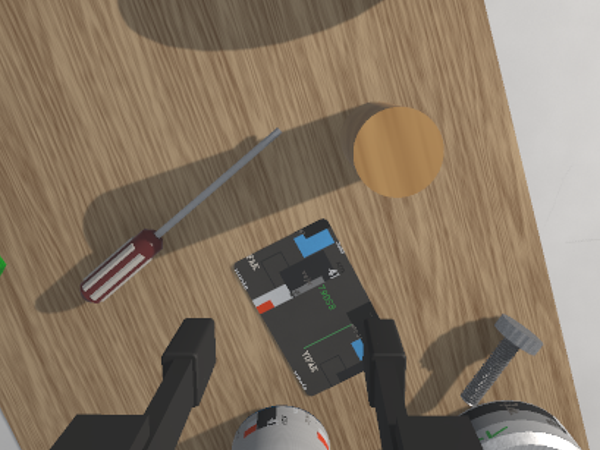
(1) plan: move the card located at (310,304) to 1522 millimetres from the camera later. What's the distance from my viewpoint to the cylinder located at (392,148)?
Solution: About 202 millimetres.
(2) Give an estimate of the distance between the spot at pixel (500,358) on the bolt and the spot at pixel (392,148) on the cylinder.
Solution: 139 millimetres or so.
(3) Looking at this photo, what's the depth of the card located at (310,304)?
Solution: The card located at (310,304) sits about 280 millimetres away.
